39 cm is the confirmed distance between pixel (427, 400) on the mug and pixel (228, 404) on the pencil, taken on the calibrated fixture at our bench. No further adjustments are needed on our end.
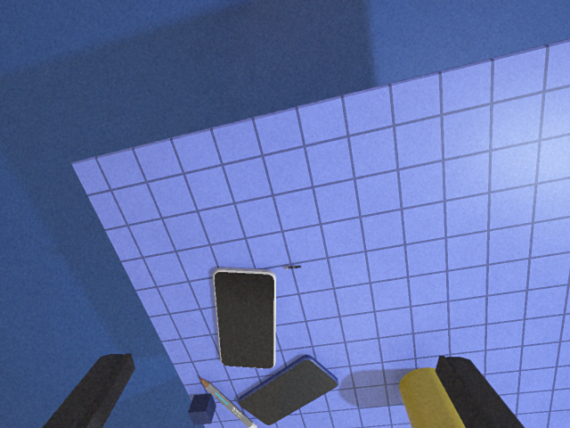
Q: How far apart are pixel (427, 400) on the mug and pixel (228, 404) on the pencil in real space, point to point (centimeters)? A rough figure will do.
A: From pixel (427, 400) on the mug to pixel (228, 404) on the pencil it is 39 cm.
